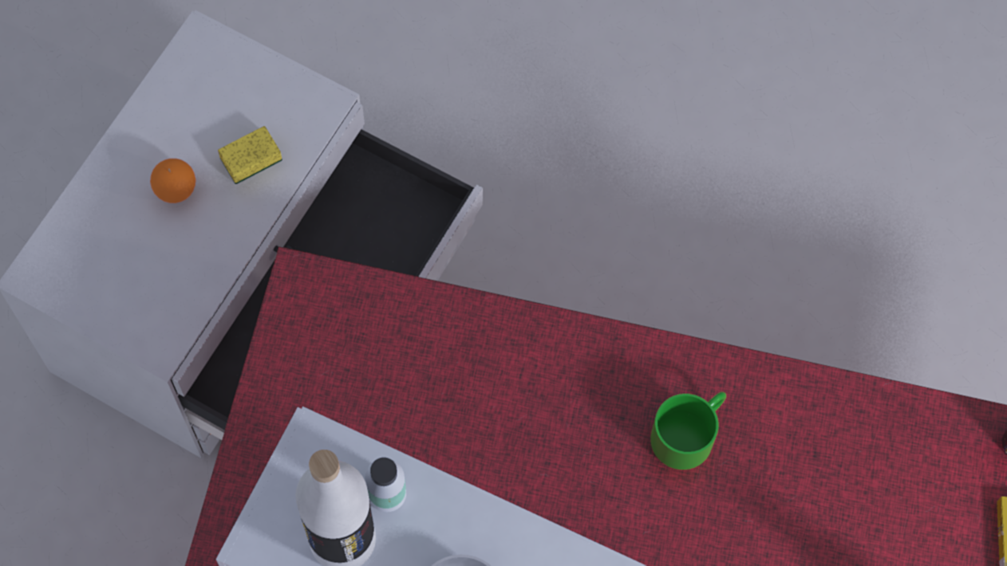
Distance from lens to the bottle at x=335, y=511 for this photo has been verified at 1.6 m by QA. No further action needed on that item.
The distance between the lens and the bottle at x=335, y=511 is 1.6 m.
